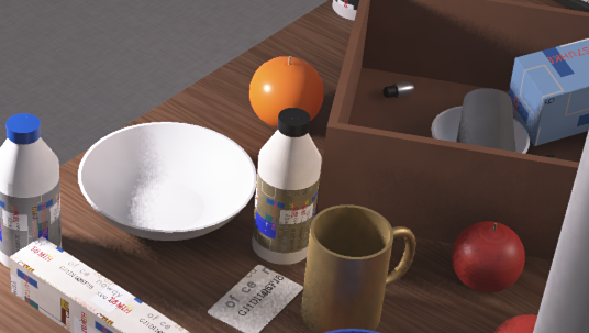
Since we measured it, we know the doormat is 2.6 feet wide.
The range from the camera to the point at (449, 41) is 5.2 feet.
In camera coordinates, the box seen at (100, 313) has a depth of 4 feet.
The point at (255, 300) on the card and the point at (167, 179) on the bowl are 0.6 feet apart.
